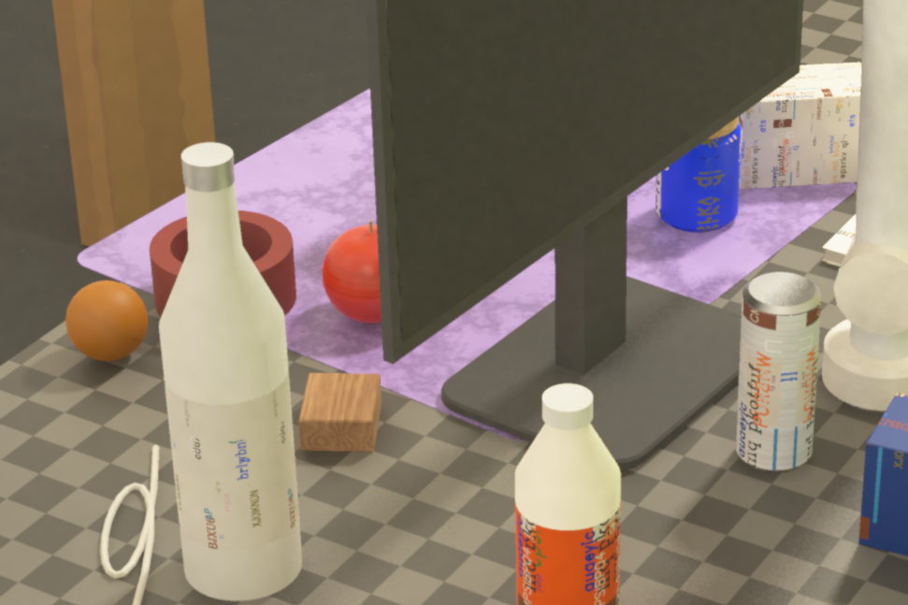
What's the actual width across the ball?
Around 0.06 metres.
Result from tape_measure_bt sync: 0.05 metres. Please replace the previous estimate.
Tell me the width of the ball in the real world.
0.05 metres.
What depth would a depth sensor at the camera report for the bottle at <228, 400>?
Around 1.34 metres.
